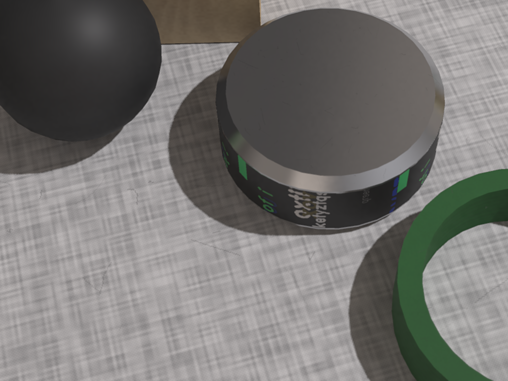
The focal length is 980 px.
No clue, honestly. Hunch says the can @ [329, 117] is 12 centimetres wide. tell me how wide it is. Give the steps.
Distance ~ 35.5 cm
Edges: (217, 118), (442, 118)
Size in pixels = 442 - 217 = 225 px
Physical size = distance * size in pixels / focal length = 35.5 * 225 / 980 = 8.2 cm
